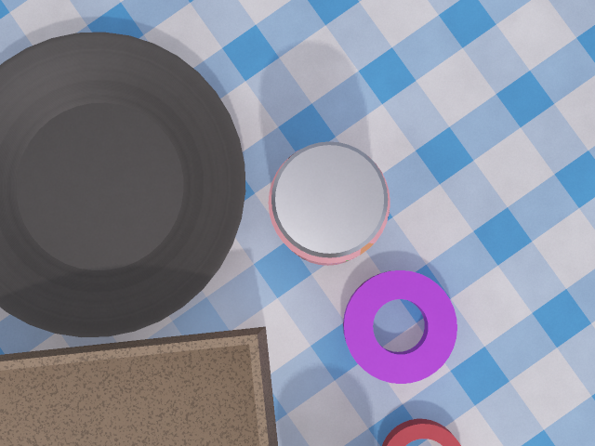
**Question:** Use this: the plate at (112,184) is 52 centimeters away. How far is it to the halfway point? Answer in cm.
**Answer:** 26 centimeters

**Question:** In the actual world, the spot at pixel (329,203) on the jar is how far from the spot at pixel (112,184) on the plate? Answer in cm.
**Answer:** 16 centimeters

